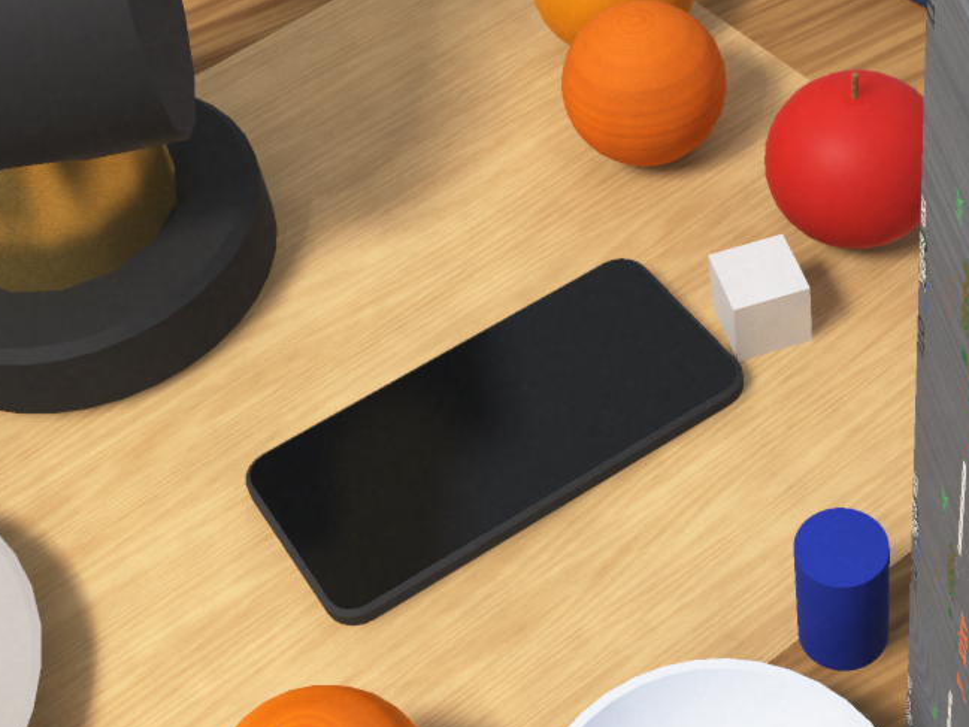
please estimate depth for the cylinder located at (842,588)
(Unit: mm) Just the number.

515

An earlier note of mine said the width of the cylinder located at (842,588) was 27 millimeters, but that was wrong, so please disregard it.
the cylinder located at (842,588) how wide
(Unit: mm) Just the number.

26

